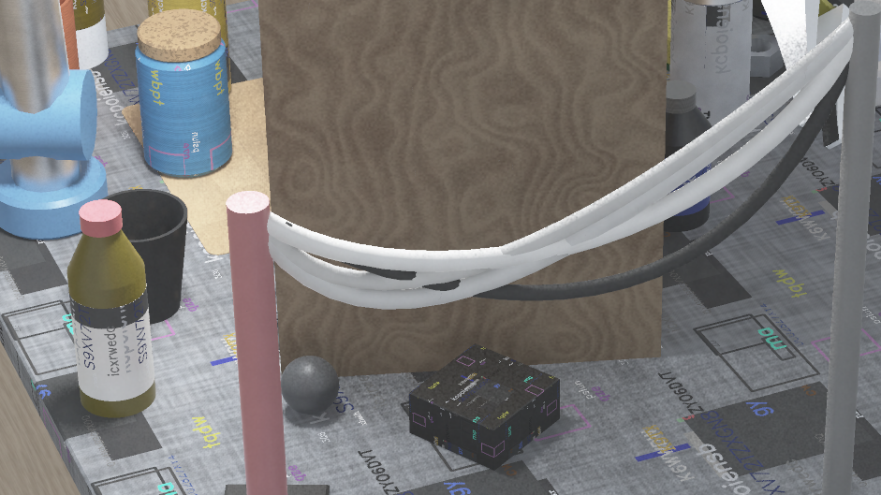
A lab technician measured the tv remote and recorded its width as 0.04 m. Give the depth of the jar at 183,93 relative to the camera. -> 2.44 m.
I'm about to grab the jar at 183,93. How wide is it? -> 0.07 m.
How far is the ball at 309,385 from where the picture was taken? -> 2.17 m.
